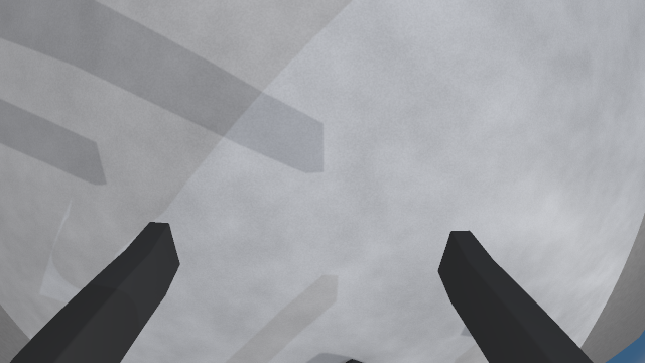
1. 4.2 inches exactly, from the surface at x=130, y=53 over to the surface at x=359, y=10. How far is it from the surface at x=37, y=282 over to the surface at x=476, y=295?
Approx. 11.8 inches.
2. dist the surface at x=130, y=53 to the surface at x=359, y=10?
4.2 inches.
